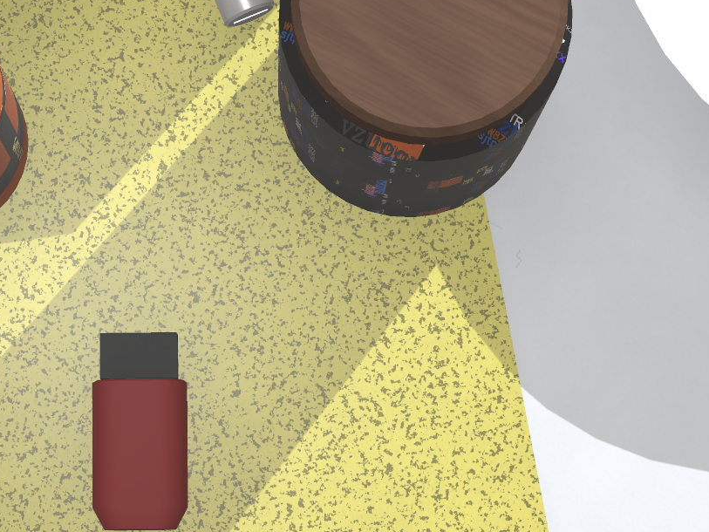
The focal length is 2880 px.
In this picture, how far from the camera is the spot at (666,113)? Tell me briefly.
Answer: About 0.815 metres.
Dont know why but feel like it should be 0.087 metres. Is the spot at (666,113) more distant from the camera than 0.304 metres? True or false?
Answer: True
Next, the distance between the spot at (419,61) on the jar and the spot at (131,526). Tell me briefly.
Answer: 0.17 metres or so.
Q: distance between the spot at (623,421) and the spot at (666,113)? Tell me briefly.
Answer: ~0.088 metres
